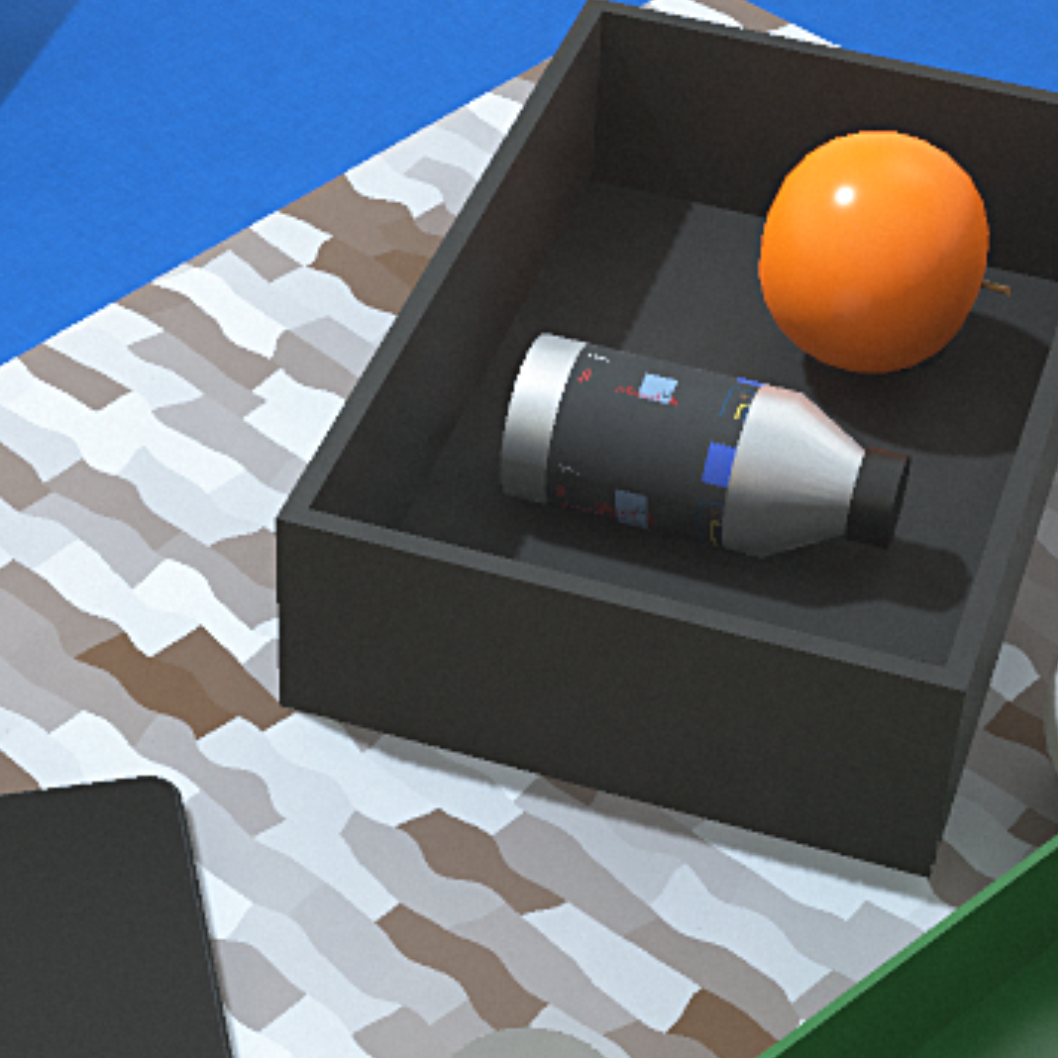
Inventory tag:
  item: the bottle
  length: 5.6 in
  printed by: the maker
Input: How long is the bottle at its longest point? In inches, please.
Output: 5.6 in
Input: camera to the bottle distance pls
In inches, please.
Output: ~41.4 in
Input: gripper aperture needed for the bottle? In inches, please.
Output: ~2.3 in
